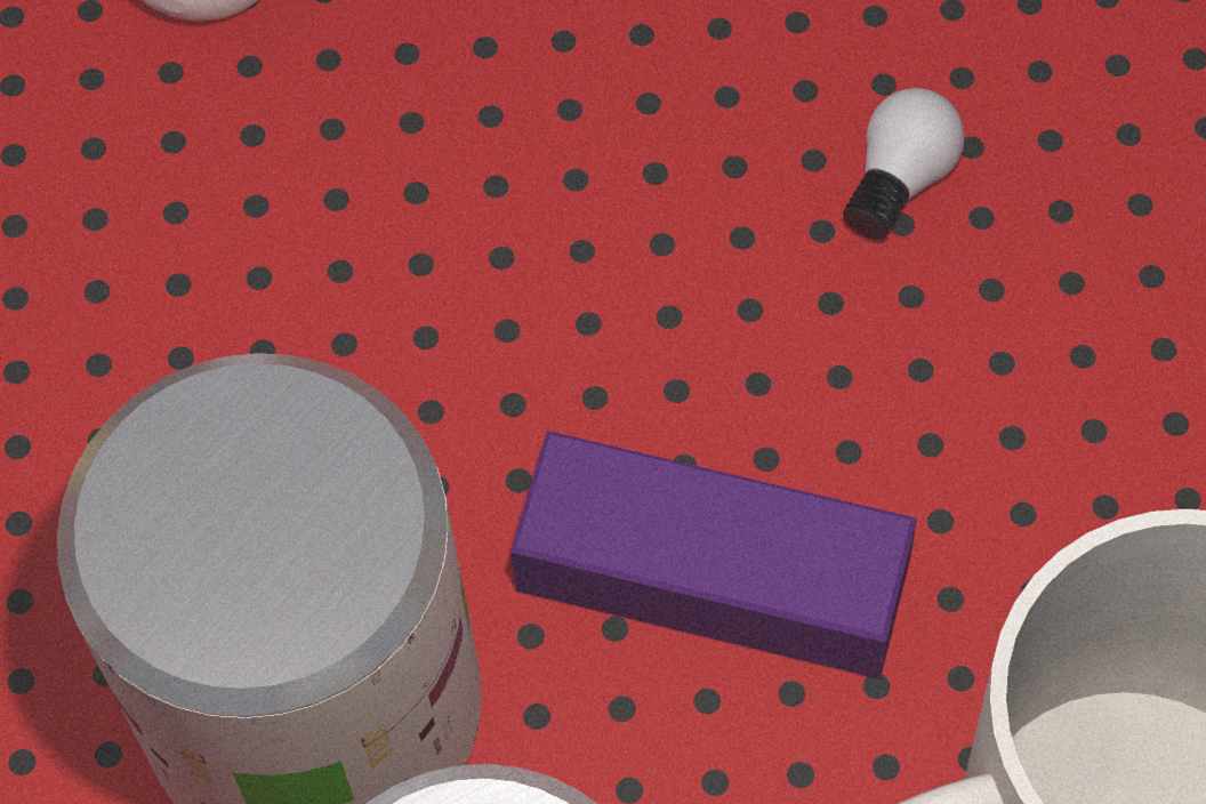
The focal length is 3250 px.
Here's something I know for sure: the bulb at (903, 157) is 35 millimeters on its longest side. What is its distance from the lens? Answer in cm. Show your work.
Physical size ≈ 3.5 cm (your figure)
Edges: (844, 209), (950, 102)
Size in pixels = √((950 − 844)² + (209 − 102)²) = 151 px
Distance from the camera = focal length × physical size ÷ size in pixels = 3250 × 3.5 ÷ 151 = 75.3 cm
